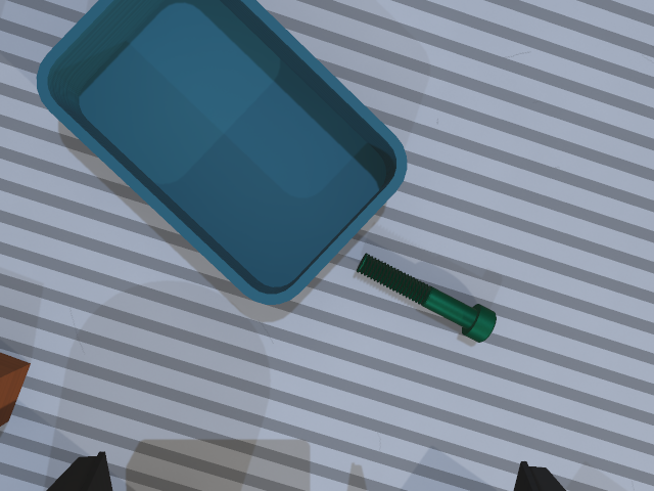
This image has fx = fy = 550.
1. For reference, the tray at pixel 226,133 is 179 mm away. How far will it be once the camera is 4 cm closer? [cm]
13.9 cm.
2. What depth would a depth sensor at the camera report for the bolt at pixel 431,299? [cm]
17.5 cm.
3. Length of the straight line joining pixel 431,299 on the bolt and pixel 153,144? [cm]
10.2 cm.
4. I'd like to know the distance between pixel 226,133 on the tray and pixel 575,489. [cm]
16.7 cm.
